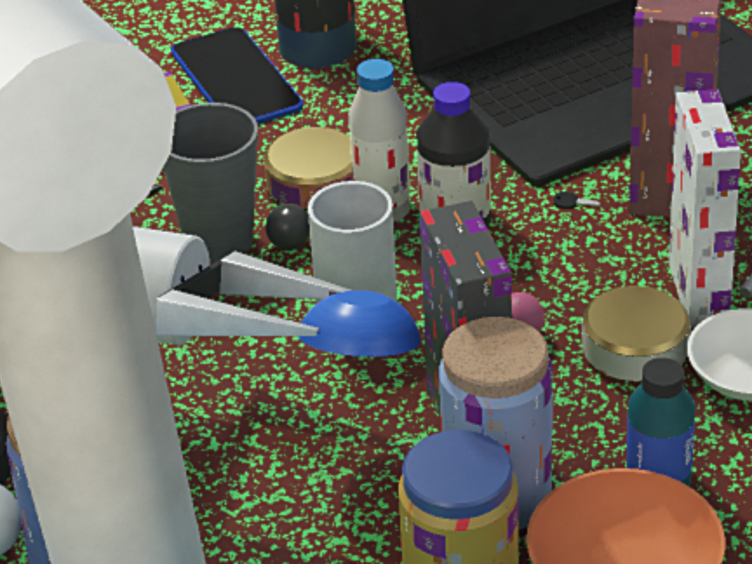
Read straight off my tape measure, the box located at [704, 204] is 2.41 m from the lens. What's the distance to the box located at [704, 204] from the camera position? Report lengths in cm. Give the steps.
Depth = 241.0 cm (as stated)
No estimate is needed, so the answer is 241.0 cm.
